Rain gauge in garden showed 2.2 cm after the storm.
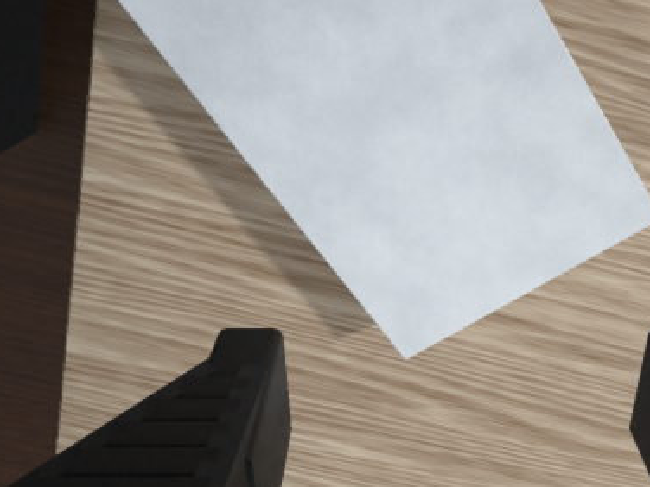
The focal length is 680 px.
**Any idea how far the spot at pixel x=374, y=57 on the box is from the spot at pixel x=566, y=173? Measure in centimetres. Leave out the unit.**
10.6

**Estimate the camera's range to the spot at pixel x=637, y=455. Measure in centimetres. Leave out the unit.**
44.2

